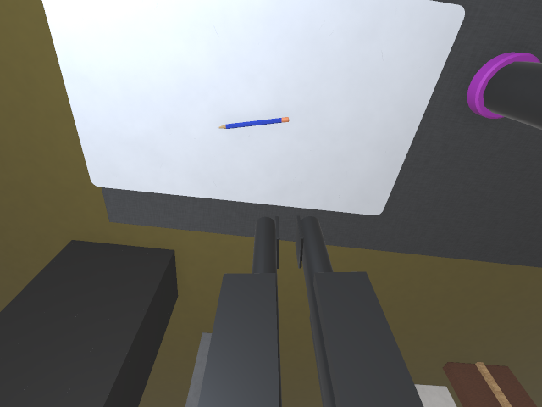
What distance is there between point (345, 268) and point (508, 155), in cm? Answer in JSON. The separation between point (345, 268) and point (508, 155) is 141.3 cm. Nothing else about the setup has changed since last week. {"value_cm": 141.3}
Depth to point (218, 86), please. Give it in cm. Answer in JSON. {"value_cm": 47.8}
